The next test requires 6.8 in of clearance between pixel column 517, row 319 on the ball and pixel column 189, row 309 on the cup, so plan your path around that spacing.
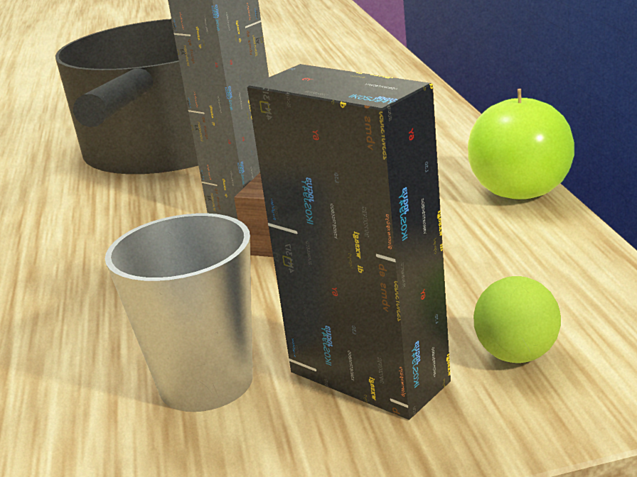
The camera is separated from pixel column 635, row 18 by 46.1 in.
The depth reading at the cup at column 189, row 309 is 18.2 in.
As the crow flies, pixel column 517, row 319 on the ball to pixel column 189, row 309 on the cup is 6.6 in.
